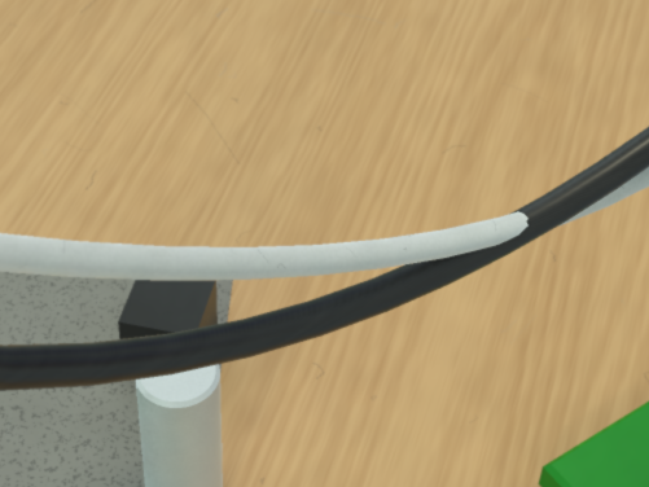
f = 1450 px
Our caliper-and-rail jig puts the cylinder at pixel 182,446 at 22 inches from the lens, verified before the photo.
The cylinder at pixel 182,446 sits 22 inches from the camera.
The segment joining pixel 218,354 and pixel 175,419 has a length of 9.3 inches.
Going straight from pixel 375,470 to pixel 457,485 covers 1.4 inches.
